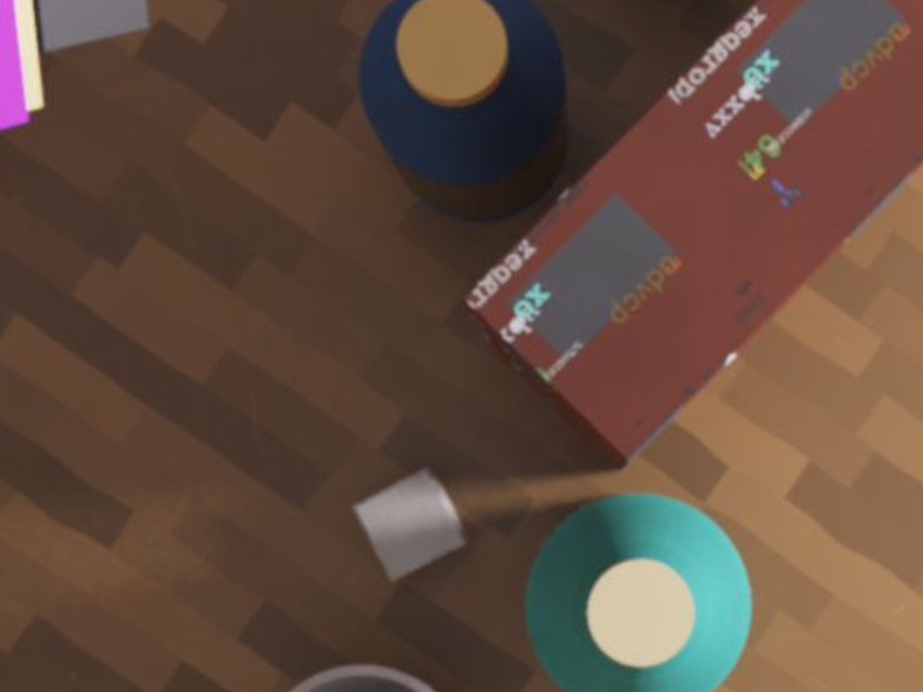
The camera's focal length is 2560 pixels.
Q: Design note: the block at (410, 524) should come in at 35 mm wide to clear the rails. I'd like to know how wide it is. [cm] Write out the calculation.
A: Depth ≈ 84.7 cm
Opposite edges: (371, 544), (450, 503)
Span in pixels = √((450 − 371)² + (544 − 503)²) = 89 px
Real span = depth × span in pixels ÷ focal length = 84.7 × 89 ÷ 2560 = 2.9 cm
